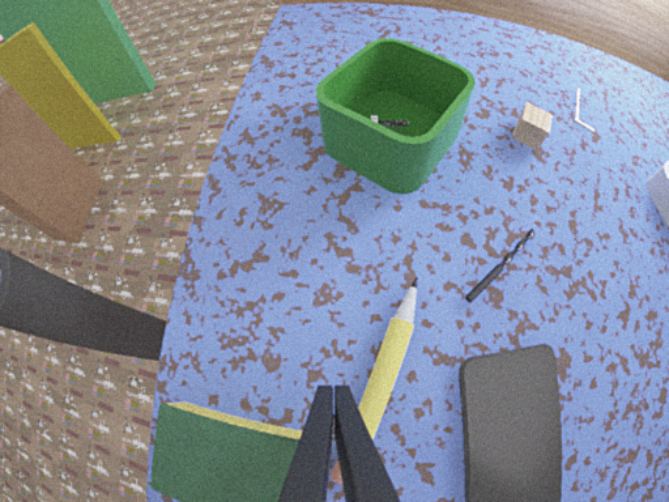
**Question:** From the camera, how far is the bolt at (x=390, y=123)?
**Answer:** 0.264 m, roughly.

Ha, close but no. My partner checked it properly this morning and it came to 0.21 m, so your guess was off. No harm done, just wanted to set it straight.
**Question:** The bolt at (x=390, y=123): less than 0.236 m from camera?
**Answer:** yes

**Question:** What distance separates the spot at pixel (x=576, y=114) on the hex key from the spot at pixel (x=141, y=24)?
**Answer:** It comes to 2.143 m.

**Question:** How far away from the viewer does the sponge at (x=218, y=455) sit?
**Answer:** The depth is 0.126 m.

